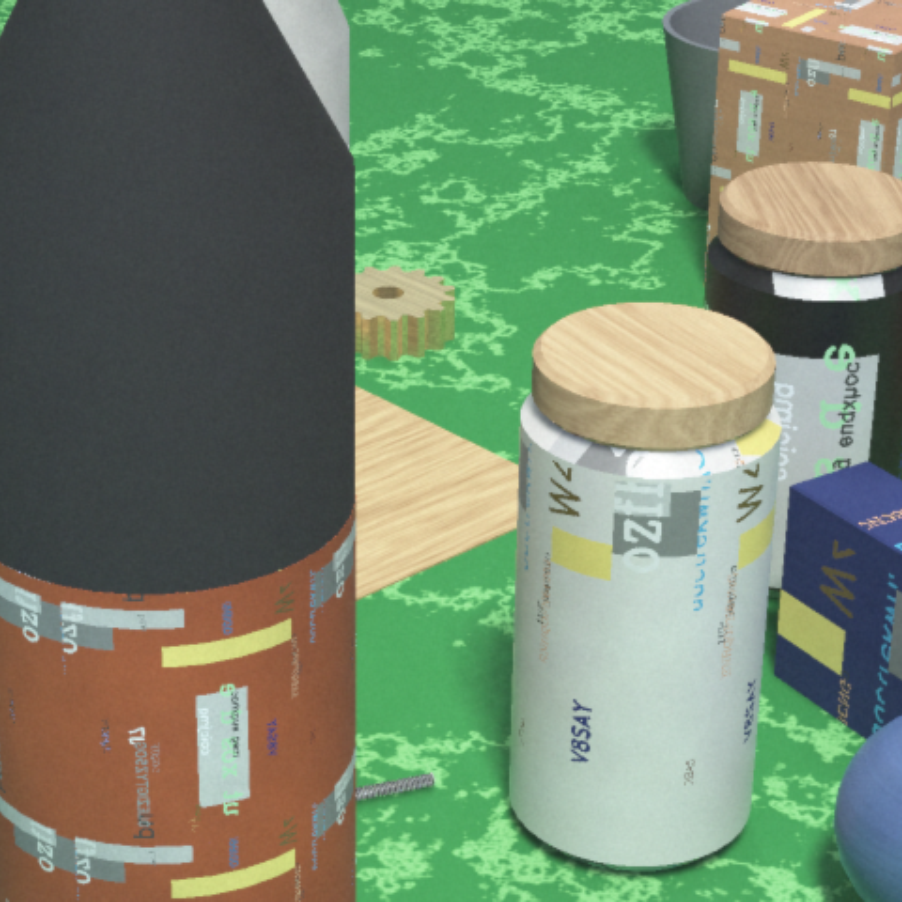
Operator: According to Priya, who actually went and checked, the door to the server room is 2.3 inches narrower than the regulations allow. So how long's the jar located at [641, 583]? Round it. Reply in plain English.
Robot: The true length of the jar located at [641, 583], not its pixel size, is 6 inches.
